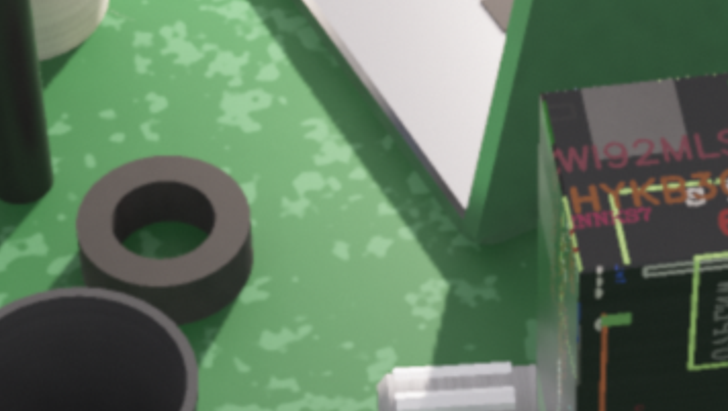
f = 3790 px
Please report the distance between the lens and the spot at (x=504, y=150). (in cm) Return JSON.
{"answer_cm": 111.2}
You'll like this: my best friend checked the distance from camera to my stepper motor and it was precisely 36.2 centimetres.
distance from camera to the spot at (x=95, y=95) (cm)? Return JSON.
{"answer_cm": 121.5}
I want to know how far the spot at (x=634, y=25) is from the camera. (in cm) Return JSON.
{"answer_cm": 108.3}
